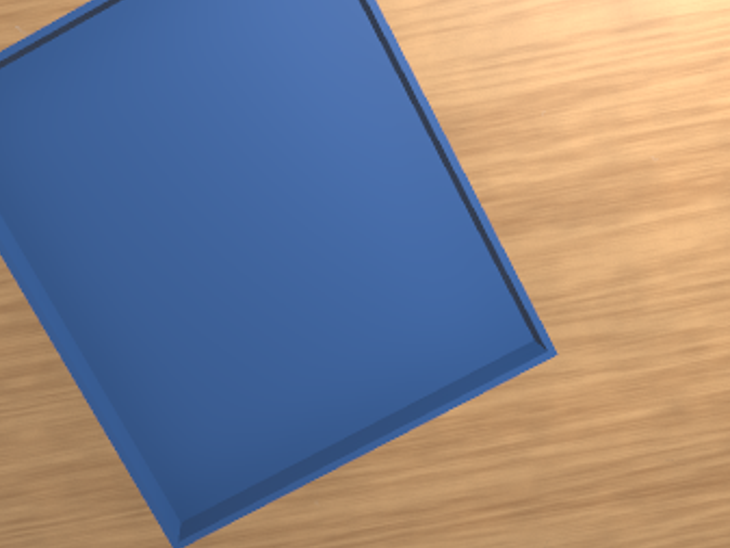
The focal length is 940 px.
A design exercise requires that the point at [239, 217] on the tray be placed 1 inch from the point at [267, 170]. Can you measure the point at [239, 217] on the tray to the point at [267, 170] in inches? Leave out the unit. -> 1.1
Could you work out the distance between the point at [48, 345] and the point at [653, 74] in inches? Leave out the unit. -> 13.5
